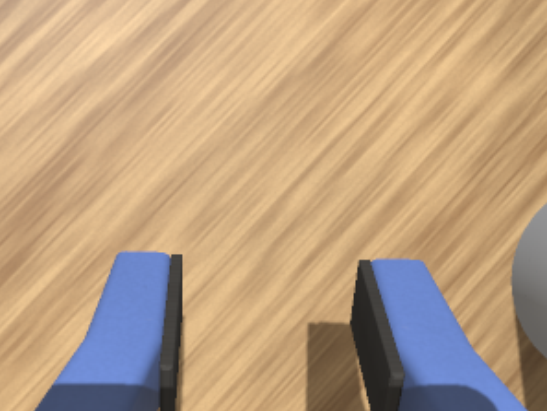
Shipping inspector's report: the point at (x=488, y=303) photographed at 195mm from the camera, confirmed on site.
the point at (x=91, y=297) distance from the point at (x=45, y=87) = 52mm
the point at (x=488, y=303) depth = 195mm
